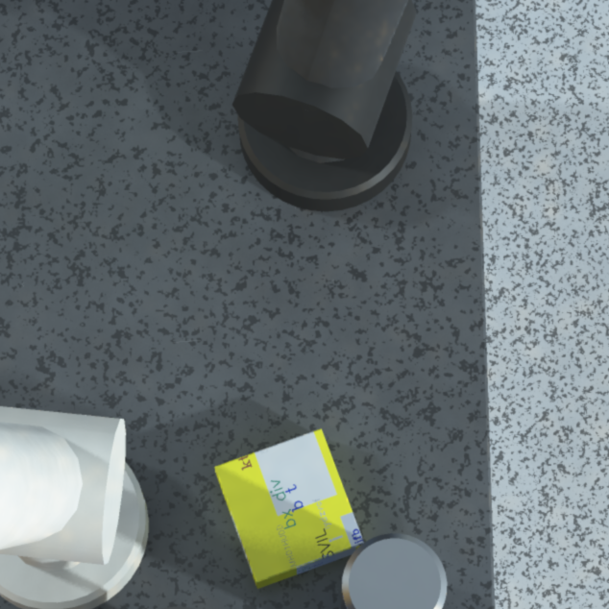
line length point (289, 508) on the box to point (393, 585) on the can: 0.13 m
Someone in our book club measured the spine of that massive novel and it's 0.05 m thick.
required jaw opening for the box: 0.08 m
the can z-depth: 1.48 m
